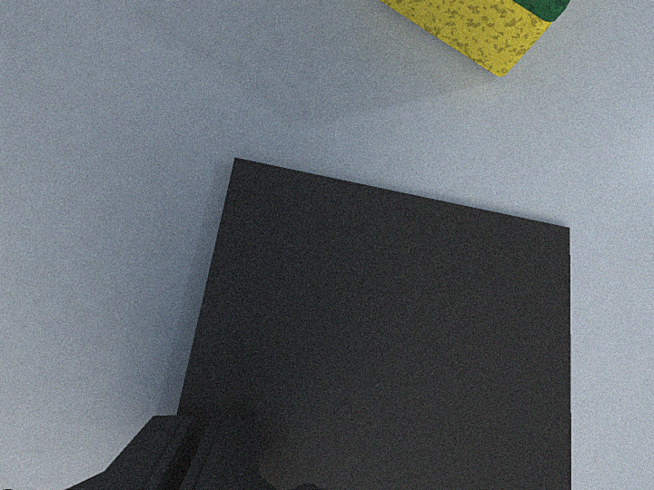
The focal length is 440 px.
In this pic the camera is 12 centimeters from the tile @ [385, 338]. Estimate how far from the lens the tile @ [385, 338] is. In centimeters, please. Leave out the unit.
12
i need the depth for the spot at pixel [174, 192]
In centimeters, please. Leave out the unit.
12.3
